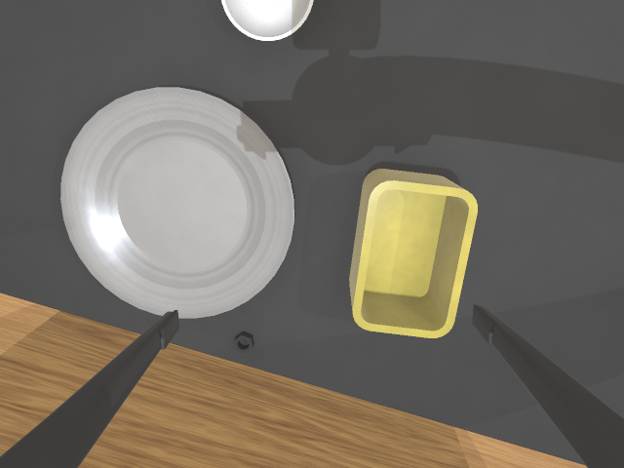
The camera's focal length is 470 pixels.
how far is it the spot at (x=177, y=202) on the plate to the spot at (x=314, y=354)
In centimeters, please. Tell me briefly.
22 cm or so.
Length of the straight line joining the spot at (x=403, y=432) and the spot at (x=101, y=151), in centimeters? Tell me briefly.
I get 93.7 cm.
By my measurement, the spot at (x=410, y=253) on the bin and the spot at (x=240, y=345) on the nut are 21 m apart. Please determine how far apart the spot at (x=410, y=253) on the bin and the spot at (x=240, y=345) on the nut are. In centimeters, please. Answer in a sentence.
About 21 cm, going by the photo. Is 21 m a typo?
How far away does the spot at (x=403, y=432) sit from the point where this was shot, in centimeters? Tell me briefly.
The spot at (x=403, y=432) sits about 109 cm away.
